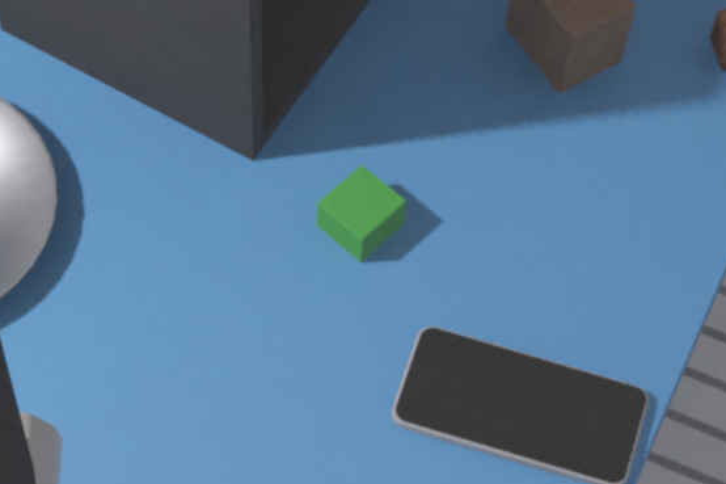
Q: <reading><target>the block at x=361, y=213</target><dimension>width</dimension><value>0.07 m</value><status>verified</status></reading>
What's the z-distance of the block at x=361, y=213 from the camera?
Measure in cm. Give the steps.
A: Actual span = 7.0 cm (as stated)
Endpoints: (333, 237), (389, 188)
Span in the image = sqrt((389 - 333)^2 + (237 - 188)^2) = 74 px
Focal length: about 1870 px
Depth = focal length * actual span / span in the image = 1870 * 7.0 / 74 = 176.9 cm
